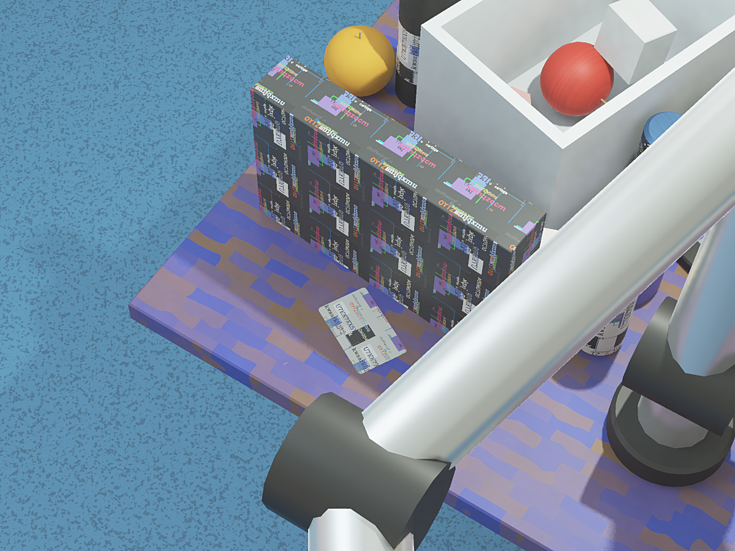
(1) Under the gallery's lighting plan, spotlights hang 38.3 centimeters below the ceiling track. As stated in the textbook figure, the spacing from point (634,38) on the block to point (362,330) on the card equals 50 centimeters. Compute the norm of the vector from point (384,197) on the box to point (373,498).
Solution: 56 centimeters
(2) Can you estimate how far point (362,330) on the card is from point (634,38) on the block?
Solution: 50 centimeters
